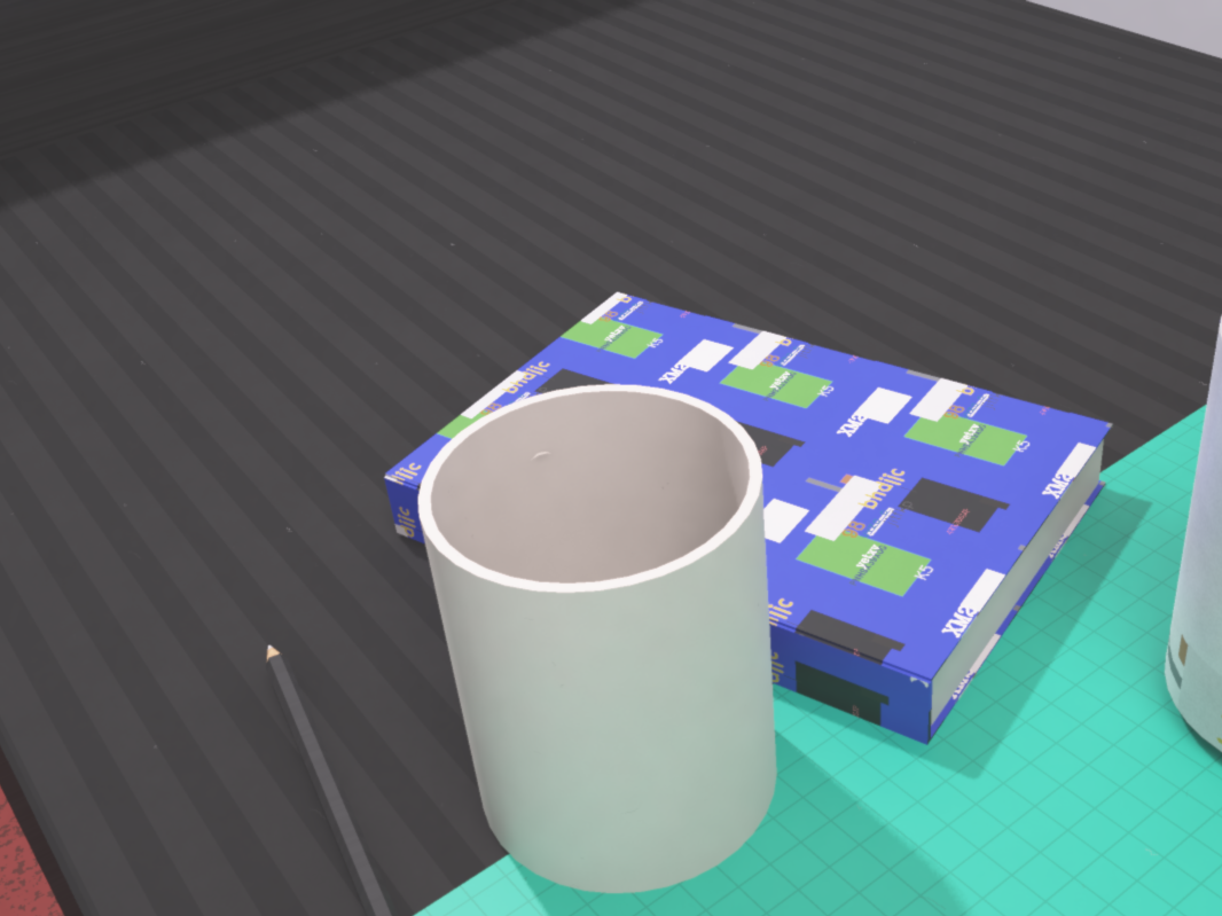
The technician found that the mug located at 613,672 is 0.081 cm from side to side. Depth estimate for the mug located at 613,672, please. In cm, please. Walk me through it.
0.081 cm can't be right, so I'll go by the picture.
Physical size ~ 8.1 cm
Opposite edges: (448, 649), (768, 629)
Size in pixels = sqrt((768 - 448)**2 + (649 - 629)**2) = 321 px
Focal length ~ 1490 px
Distance from the camera = focal length * physical size / size in pixels = 1490 * 8.1 / 321 = 37.6 cm
